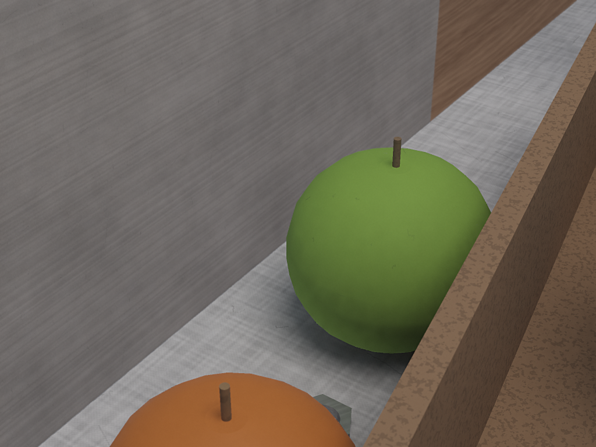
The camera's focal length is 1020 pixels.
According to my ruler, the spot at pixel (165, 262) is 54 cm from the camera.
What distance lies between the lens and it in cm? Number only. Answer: 54
